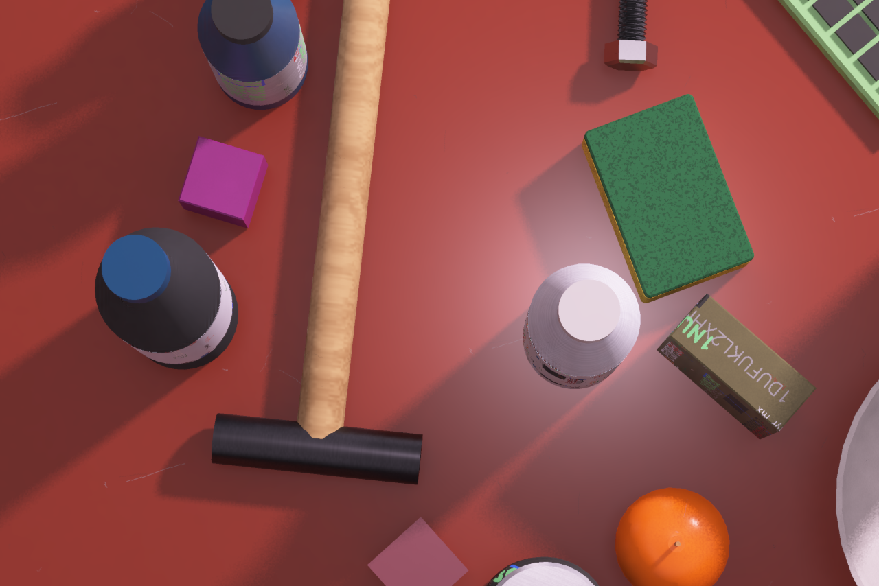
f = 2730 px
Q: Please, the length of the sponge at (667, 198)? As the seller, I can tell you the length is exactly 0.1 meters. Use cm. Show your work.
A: Real size = 10.0 cm (from the question)
Answer: 10.0 cm
